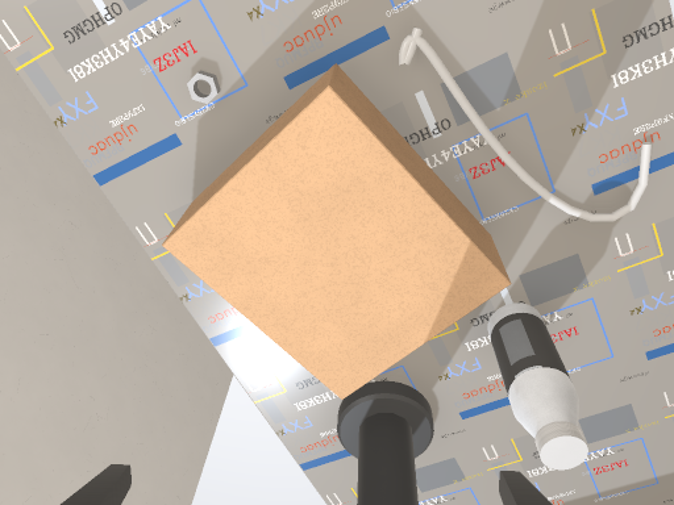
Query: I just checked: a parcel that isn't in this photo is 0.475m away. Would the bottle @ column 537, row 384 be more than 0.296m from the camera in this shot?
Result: Yes
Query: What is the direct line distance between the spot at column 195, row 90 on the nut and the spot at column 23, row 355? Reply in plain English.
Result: Straight-line distance, the spot at column 195, row 90 on the nut to the spot at column 23, row 355: 0.535m.
